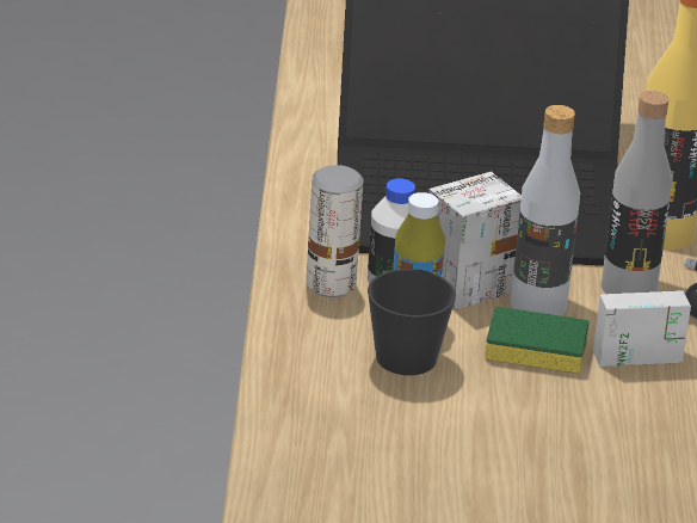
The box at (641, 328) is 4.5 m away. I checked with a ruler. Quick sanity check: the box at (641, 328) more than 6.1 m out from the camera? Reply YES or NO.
NO.
